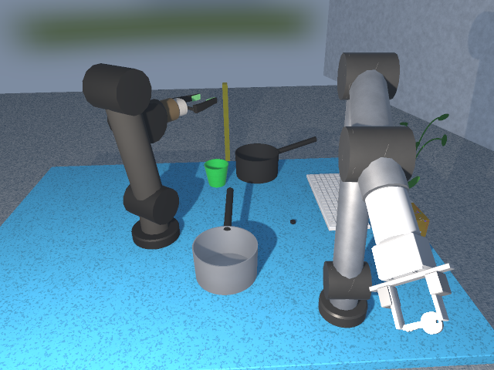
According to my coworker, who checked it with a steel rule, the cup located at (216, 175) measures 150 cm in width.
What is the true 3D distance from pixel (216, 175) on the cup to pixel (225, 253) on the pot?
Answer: 38.9 cm.
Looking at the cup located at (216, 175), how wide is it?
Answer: 150 cm can't be right. It looks like about 7.3 cm.
